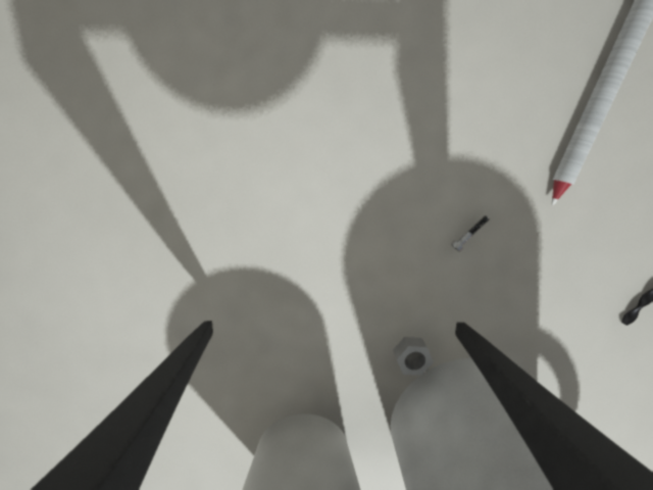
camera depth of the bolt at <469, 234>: 0.152m
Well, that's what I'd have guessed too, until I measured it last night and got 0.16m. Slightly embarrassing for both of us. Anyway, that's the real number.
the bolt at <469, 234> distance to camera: 0.16m
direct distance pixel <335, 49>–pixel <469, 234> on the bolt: 0.102m
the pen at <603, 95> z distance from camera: 0.142m
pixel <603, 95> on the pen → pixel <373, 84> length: 0.097m
